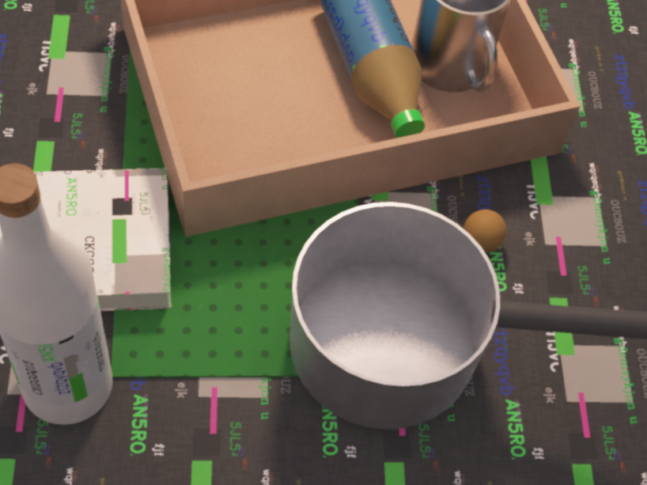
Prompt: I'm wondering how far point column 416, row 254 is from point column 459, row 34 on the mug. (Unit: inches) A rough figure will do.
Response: ~9 inches

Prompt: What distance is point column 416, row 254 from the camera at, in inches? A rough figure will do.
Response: ~41 inches

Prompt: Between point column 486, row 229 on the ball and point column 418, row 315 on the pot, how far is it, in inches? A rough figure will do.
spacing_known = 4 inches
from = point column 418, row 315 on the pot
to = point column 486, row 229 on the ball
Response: 4 inches

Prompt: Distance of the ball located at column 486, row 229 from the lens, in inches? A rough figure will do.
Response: ~42 inches

